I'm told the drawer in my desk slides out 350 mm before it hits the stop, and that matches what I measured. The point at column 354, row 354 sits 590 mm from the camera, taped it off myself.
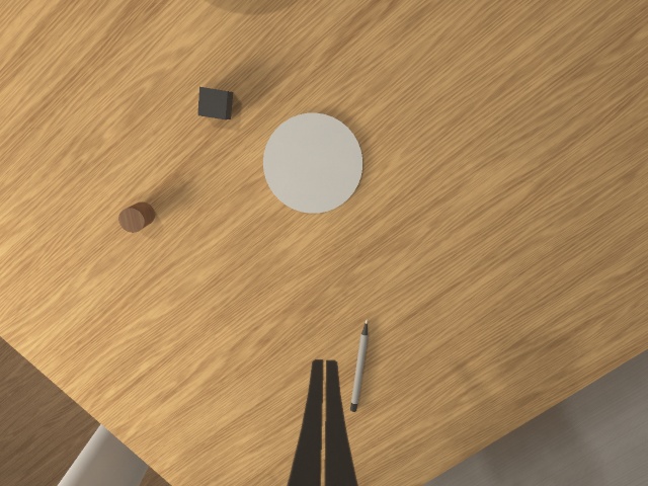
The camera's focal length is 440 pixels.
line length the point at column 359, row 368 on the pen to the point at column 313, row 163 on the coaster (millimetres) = 278
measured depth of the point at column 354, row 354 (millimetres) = 590
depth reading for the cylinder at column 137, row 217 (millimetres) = 499
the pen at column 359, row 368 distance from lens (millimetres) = 585
